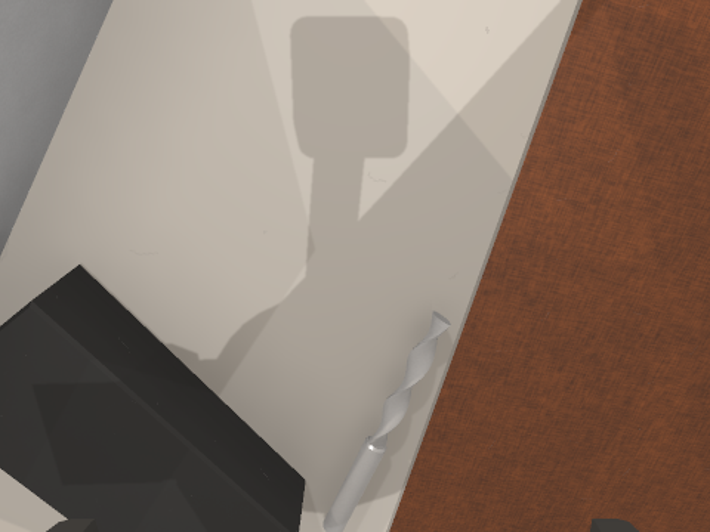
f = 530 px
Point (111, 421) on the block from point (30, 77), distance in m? 0.102m
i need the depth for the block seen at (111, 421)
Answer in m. 0.171m
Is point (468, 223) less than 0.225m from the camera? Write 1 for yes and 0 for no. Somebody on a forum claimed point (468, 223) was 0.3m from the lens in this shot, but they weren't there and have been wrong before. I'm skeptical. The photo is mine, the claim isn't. 1
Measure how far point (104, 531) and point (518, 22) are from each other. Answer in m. 0.213m
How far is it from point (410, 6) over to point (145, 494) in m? 0.176m
